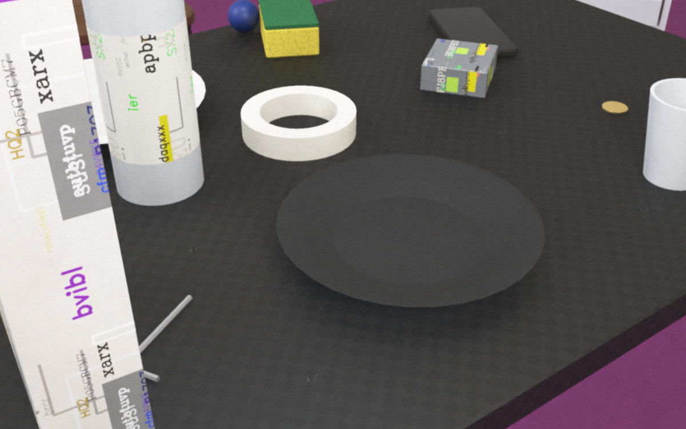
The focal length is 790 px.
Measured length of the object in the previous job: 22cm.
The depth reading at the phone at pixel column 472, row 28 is 98.3cm.
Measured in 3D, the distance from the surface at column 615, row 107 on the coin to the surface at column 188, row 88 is 44.4cm.
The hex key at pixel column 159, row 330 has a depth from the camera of 53.5cm.
